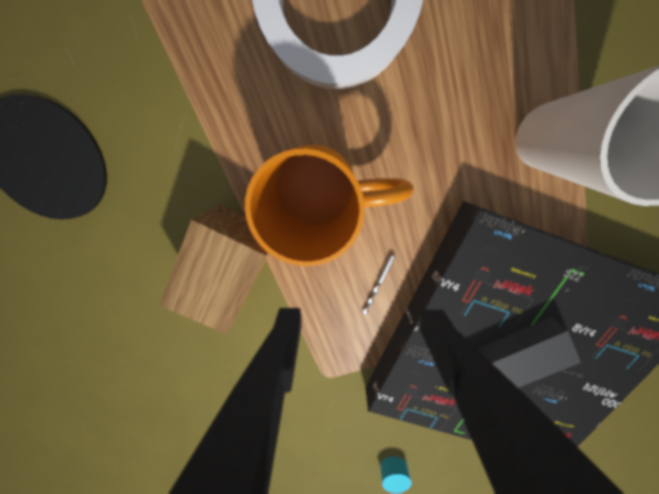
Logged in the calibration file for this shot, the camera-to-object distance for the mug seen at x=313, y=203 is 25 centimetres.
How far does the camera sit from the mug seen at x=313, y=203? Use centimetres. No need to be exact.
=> 25
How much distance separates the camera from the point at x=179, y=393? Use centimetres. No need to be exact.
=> 34
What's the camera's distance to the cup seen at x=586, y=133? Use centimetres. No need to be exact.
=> 16
